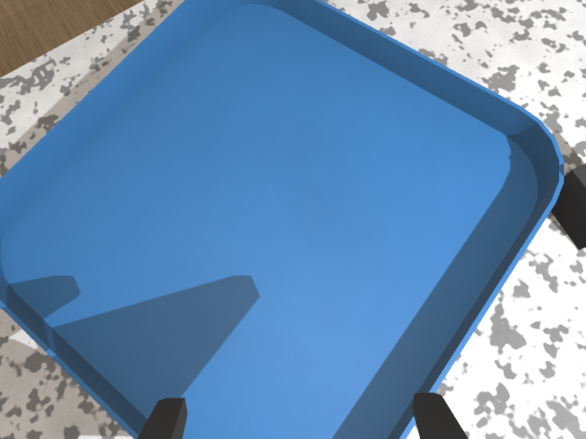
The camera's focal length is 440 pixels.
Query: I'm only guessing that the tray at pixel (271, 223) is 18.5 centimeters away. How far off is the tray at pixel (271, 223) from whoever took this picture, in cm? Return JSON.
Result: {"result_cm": 23.5}
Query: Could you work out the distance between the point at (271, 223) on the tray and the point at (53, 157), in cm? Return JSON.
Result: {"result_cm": 12.9}
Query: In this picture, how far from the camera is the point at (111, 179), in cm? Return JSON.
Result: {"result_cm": 25.1}
